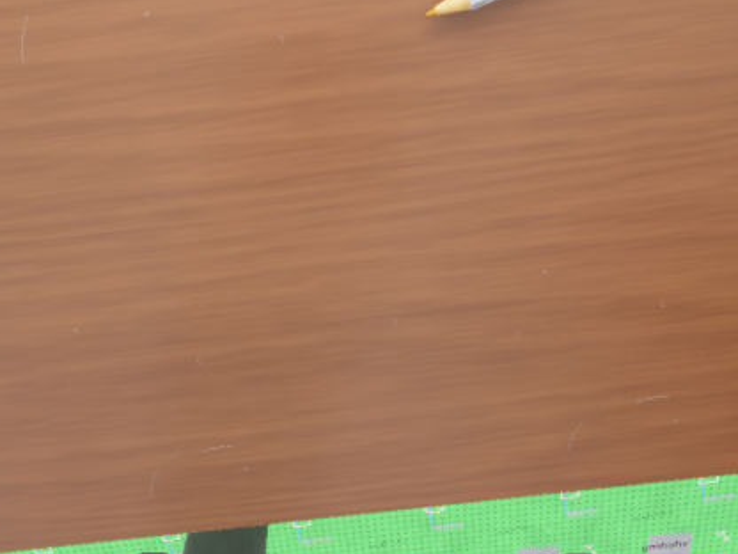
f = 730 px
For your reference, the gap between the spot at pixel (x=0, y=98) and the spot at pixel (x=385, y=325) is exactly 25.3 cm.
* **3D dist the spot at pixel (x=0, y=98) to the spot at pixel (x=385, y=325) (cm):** 25.3
